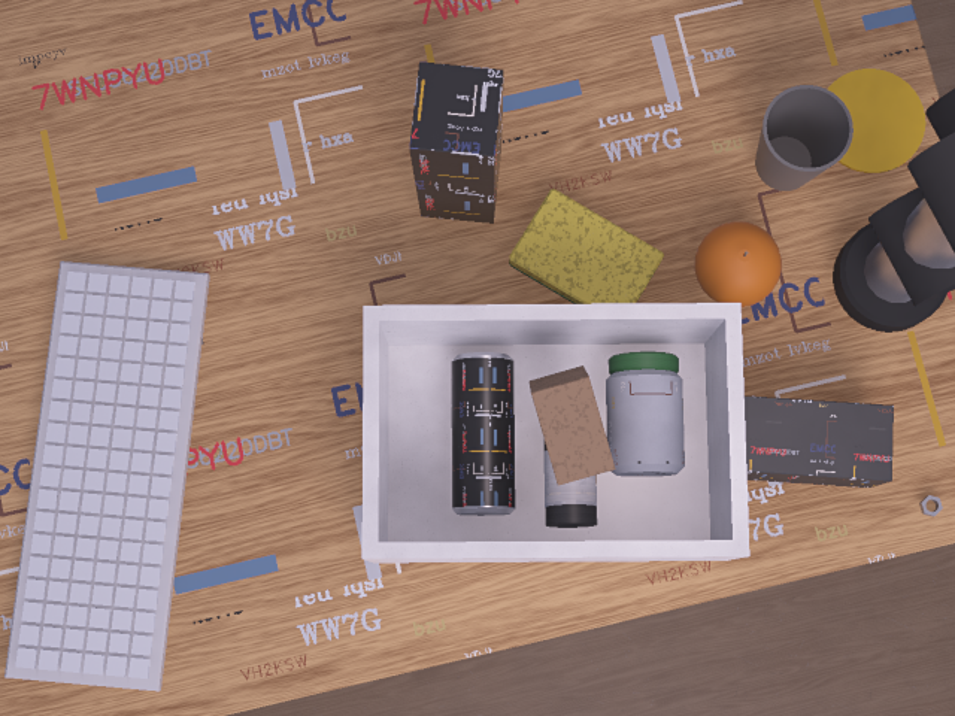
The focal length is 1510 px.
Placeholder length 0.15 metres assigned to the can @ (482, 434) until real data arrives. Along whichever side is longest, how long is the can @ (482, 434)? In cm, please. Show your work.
Depth ≈ 124.7 cm
Edge pixels: (483, 352), (483, 515)
Apparent span = 515 - 352 = 163 px
Physical span = depth * apparent span / focal length = 124.7 * 163 / 1510 = 13.5 cm
